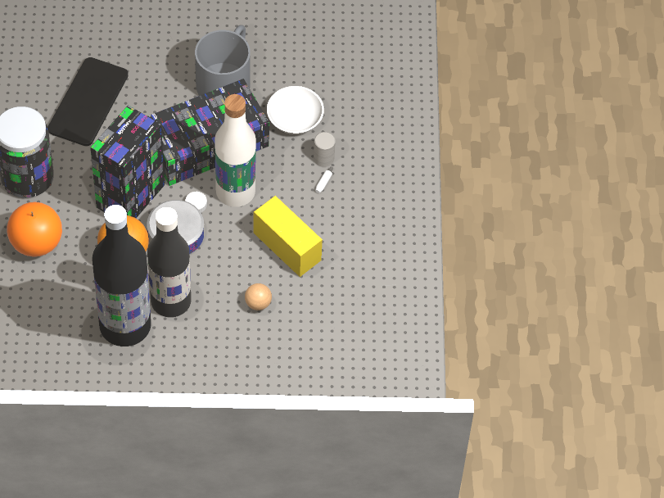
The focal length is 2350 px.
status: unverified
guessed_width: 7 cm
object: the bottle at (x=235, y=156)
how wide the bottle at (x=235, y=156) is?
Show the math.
Depth ≈ 343.5 cm
Opposite edges: (215, 150), (255, 150)
Apparent size = 255 - 215 = 40 px
Real size = depth × apparent size / focal length = 343.5 × 40 / 2350 = 5.8 cm
